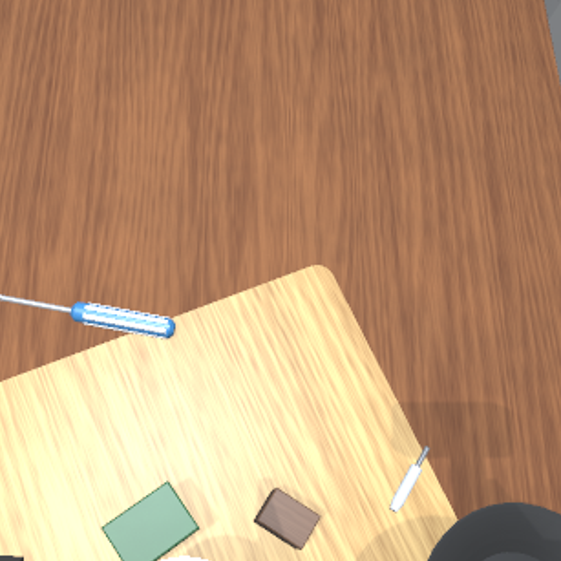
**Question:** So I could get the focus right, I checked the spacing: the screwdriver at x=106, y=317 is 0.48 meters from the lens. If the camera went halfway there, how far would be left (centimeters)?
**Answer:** 24cm.

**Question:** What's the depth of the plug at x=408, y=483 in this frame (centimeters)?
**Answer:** 46.1cm.

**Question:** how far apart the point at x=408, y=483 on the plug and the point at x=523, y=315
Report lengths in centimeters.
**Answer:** 20.1cm.

